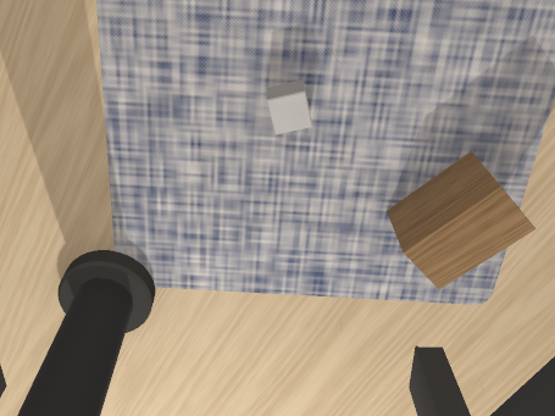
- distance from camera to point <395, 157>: 457 mm
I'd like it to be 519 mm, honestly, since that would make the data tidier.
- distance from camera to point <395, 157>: 457 mm
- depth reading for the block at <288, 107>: 399 mm
